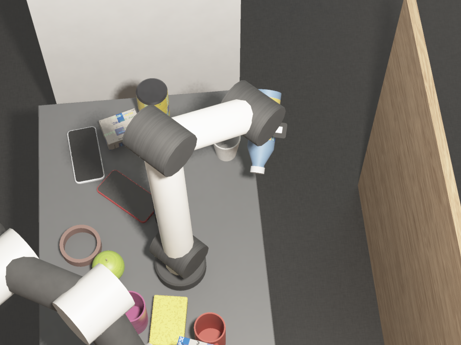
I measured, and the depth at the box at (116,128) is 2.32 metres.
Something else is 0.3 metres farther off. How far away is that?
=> 2.62 metres
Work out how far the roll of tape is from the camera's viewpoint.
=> 2.22 metres
